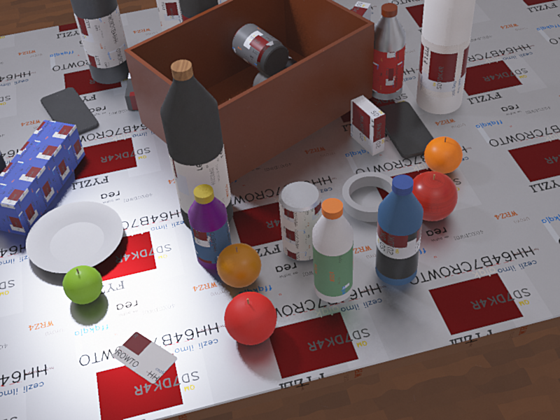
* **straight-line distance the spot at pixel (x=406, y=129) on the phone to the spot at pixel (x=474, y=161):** 0.142 m
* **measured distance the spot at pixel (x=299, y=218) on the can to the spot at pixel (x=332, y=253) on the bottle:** 0.097 m
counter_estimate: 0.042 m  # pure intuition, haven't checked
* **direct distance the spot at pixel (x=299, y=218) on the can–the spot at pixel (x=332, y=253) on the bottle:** 0.097 m
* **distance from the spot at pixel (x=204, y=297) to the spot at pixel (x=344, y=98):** 0.503 m
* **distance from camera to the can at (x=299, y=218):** 1.188 m
